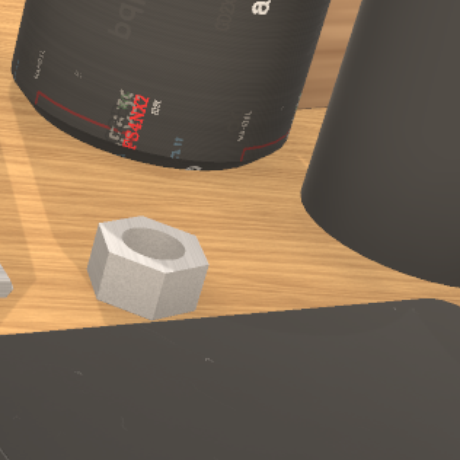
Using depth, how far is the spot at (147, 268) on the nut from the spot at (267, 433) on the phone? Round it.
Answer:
6 centimeters.
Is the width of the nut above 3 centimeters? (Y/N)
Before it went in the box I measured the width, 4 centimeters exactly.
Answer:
Y.
